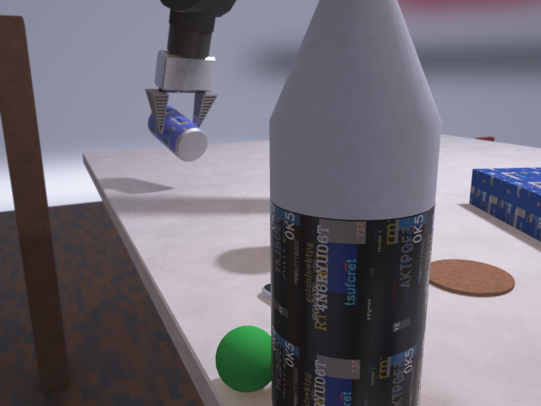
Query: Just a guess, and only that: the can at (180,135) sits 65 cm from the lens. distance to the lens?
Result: Approx. 85.2 cm
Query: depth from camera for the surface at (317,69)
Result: Approx. 19.4 cm
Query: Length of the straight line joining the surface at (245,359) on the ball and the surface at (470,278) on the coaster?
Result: Approx. 29.1 cm
